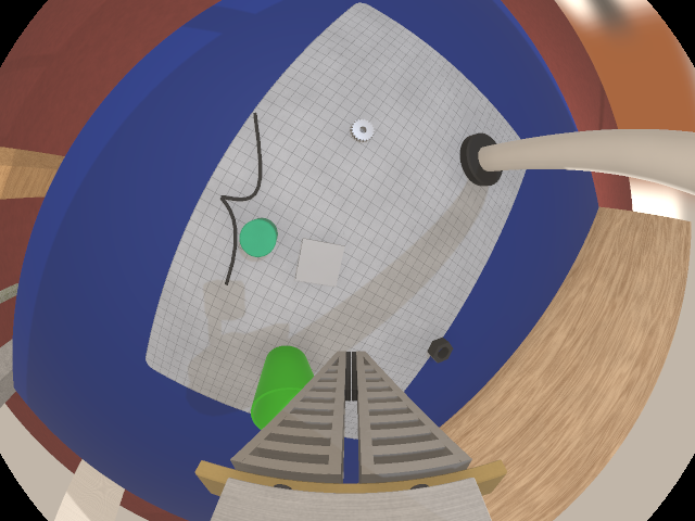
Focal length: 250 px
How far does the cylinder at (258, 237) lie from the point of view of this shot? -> ~25.5 centimetres
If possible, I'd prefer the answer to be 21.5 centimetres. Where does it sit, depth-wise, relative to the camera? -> ~25.5 centimetres
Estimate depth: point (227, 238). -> ~28.8 centimetres
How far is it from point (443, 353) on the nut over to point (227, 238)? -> ~39.9 centimetres
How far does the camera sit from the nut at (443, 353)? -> ~40.4 centimetres
